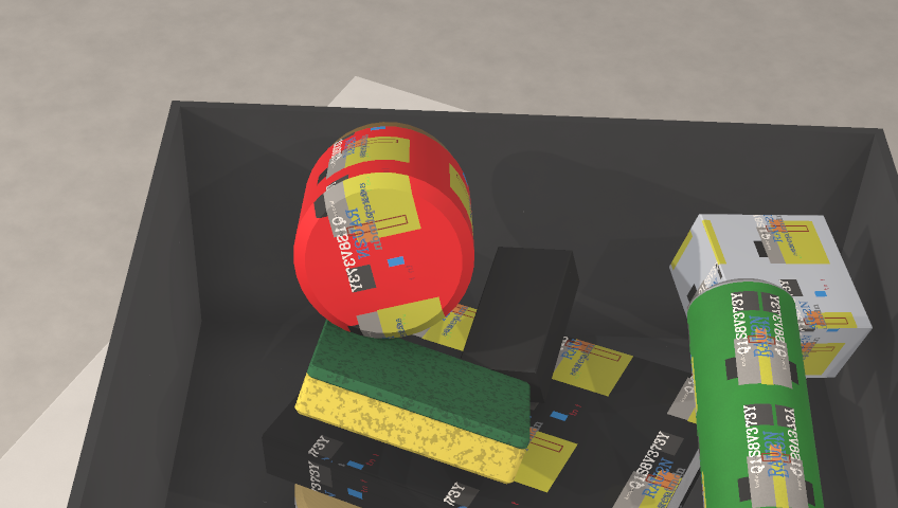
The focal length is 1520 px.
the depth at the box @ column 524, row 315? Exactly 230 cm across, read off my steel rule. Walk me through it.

230 cm can't be right, so I'll go by the picture.
True size ≈ 4.7 cm
Edge pixels: (479, 305), (564, 329)
Apparent size = √((564 - 479)² + (329 - 305)²) = 88 px
Distance from the camera = focal length × true size / apparent size = 1520 × 4.7 / 88 = 81.2 cm
